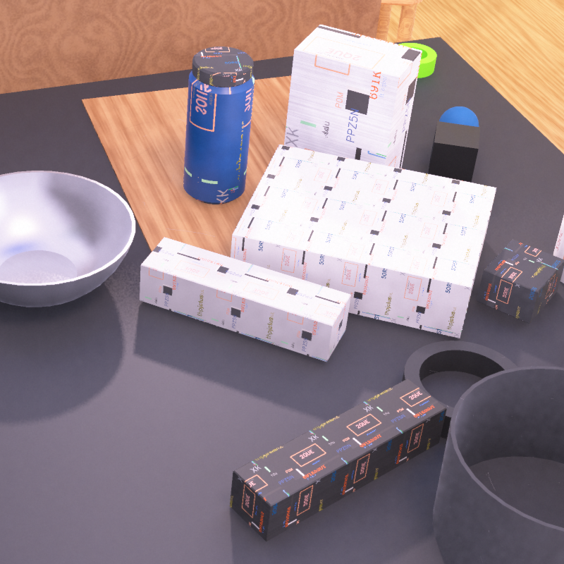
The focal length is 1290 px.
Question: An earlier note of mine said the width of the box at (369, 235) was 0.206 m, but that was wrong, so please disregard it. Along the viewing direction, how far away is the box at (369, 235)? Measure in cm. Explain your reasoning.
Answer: True span ≈ 21.5 cm
Edge pixels: (245, 209), (478, 263)
Span in the image = √((478 - 245)² + (263 - 209)²) = 239 px
Depth = focal length · true span / span in the image = 1290 · 21.5 / 239 = 116.0 cm
